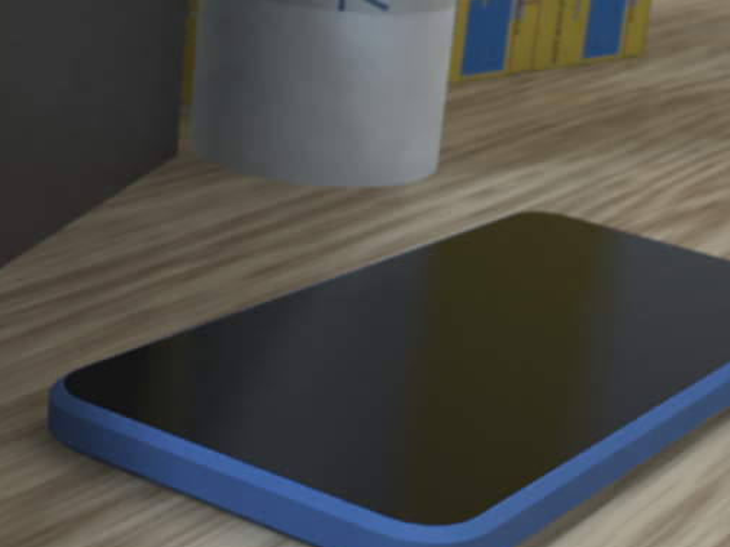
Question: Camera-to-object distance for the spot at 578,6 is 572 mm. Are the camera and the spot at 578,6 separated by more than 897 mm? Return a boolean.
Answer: False

